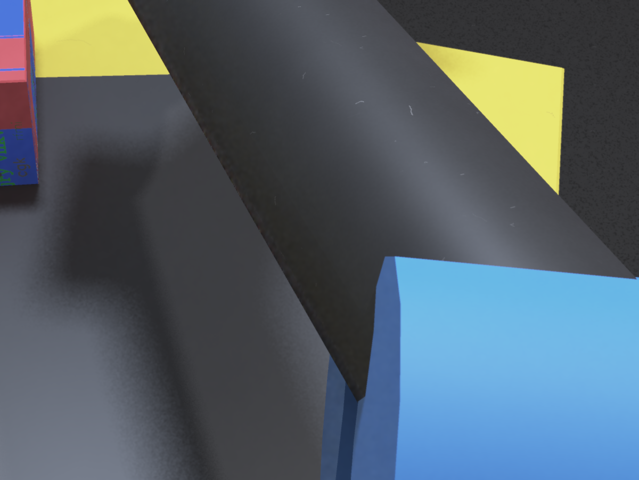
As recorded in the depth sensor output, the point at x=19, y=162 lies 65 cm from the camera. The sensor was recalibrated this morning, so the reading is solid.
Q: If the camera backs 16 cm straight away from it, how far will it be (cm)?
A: 81 cm
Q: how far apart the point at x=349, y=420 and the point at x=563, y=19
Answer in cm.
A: Approx. 196.9 cm
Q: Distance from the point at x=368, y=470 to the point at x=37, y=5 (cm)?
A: Approx. 58 cm
